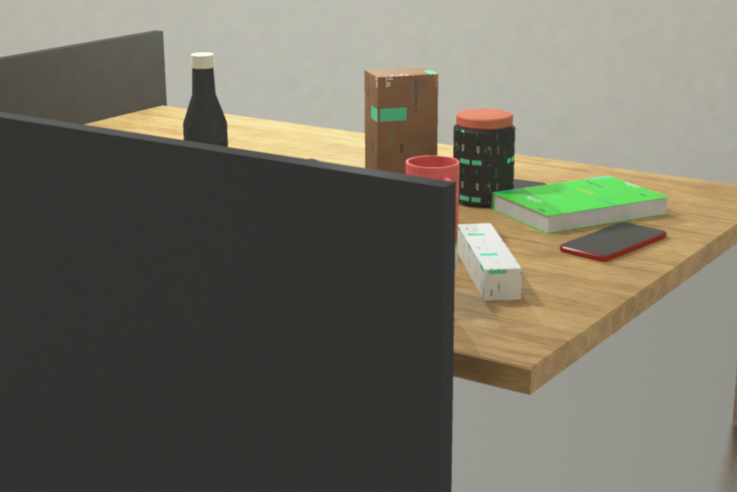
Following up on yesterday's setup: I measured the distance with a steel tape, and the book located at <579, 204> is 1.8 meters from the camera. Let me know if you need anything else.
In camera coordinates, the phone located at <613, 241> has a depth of 1.69 meters.
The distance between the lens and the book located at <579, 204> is 1.8 meters.
